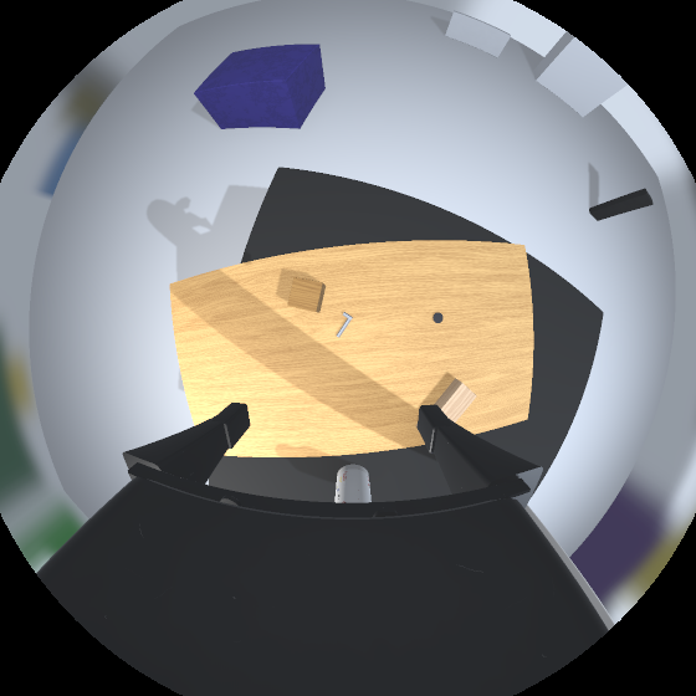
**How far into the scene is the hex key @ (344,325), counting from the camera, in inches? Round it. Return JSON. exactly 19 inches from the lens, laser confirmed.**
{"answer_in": 19}

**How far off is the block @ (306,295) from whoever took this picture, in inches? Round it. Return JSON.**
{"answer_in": 17}

